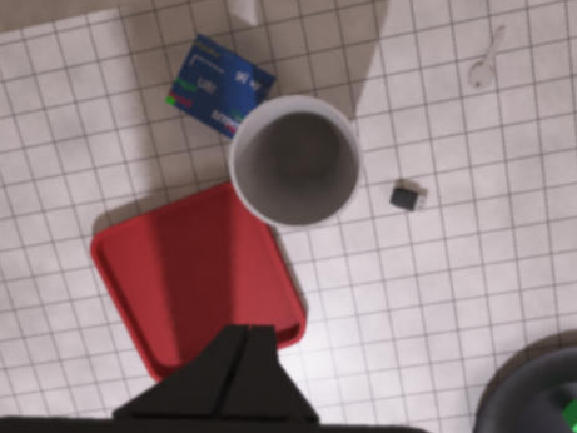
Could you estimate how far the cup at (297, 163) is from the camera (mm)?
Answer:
Looks like 441 millimeters.
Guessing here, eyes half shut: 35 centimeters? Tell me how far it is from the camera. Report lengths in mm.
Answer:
Roughly 441 millimeters from the viewpoint.
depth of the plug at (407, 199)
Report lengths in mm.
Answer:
It's 432 millimeters away.
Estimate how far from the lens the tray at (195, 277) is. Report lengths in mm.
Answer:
I'd estimate 478 millimeters.
